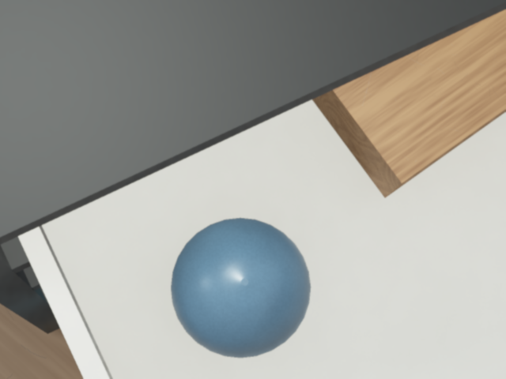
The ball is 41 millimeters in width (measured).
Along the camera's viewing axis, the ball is 407 millimeters out.
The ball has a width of 41 millimeters.
